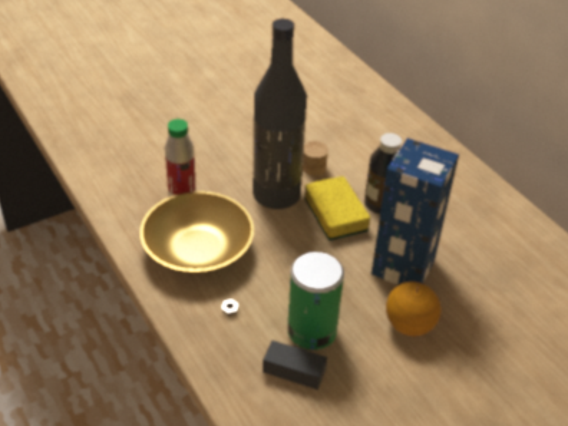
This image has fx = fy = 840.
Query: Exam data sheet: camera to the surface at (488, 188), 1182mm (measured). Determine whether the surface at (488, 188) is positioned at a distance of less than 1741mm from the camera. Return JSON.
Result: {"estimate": true}
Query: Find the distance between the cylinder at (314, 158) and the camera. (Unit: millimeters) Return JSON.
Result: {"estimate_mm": 1168}
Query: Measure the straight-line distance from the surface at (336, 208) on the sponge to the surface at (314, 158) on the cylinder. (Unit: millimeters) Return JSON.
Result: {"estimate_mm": 99}
